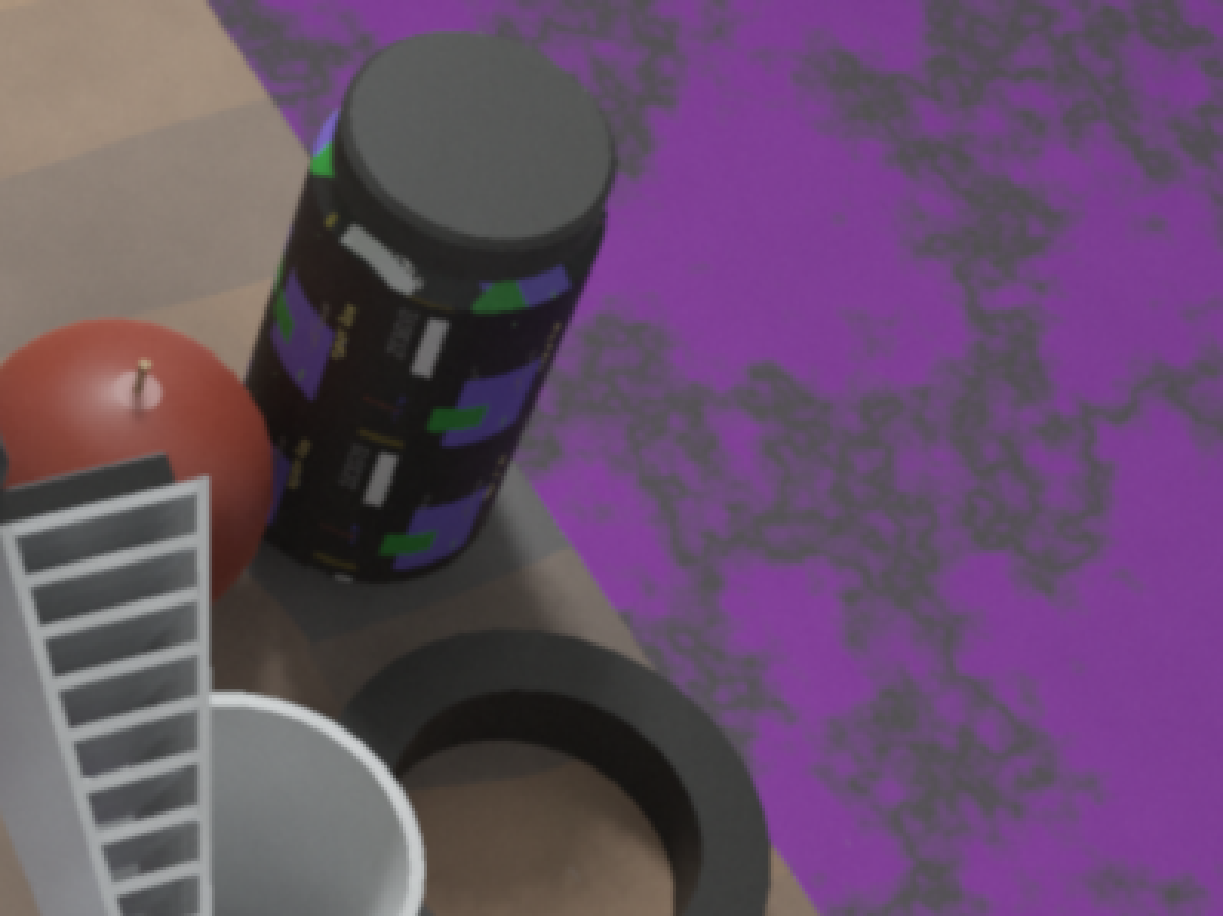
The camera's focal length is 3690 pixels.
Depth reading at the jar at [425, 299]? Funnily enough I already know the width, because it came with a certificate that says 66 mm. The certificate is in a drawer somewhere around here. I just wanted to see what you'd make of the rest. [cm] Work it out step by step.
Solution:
Physical span ≈ 6.6 cm, as given
Edges: (280, 262), (554, 353)
Span in the image = √((554 − 280)² + (353 − 262)²) = 289 px
Distance from the camera = focal length × physical span ÷ span in the image = 3690 × 6.6 ÷ 289 = 84.3 cm
